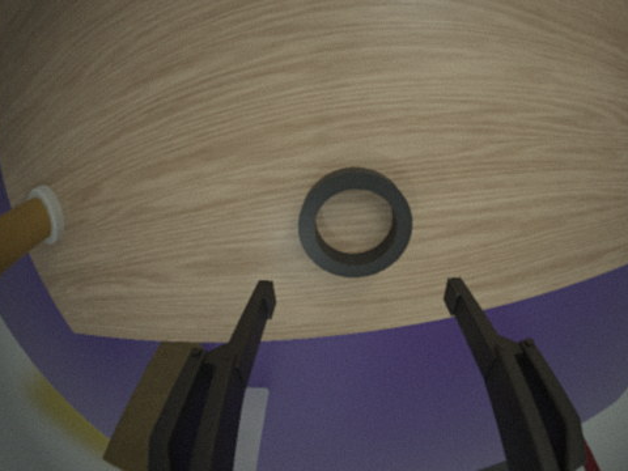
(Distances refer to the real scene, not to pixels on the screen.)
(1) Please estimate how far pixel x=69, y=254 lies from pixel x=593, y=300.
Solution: 2.299 metres
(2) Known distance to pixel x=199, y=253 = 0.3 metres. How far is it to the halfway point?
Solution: 0.15 metres
